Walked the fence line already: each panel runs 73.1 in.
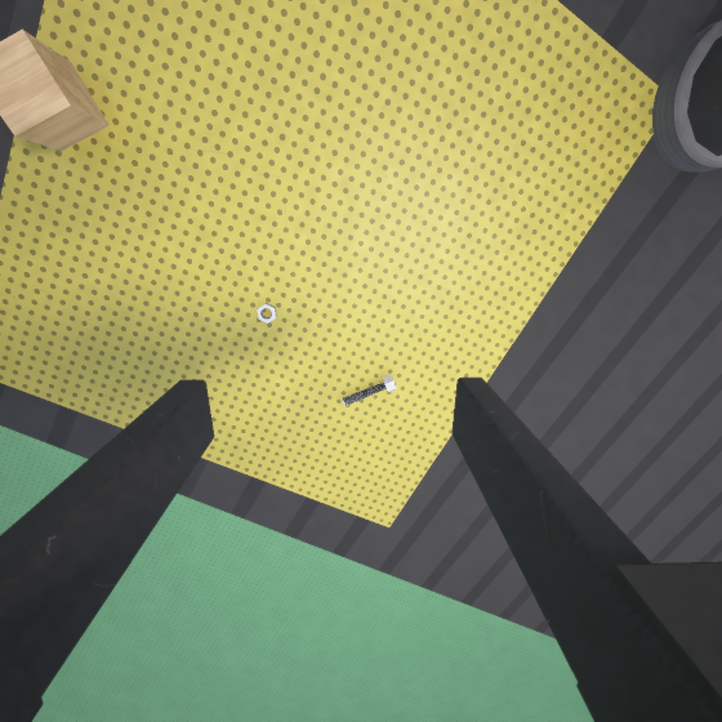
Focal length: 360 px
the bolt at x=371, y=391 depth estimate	11.5 in
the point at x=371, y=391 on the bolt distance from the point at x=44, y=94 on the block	10.4 in
